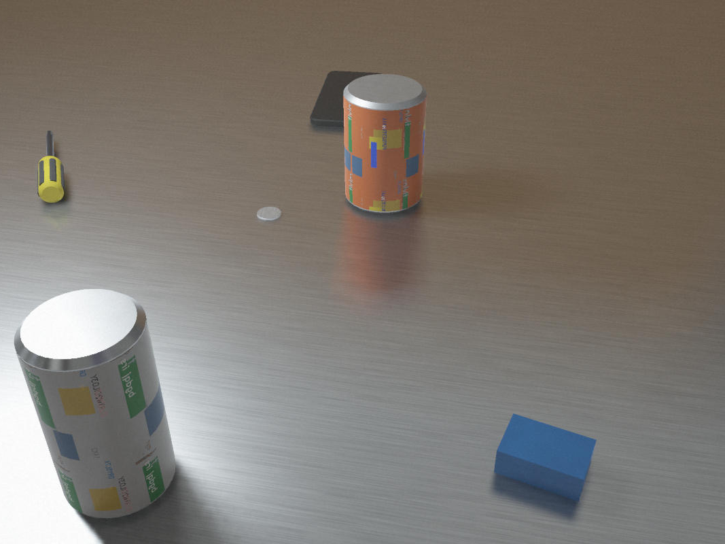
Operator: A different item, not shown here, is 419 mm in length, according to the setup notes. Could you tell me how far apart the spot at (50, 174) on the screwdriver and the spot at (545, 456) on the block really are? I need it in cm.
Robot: Close to 53.1 centimetres.
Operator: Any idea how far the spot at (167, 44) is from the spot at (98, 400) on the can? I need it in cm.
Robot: Around 80.5 centimetres.
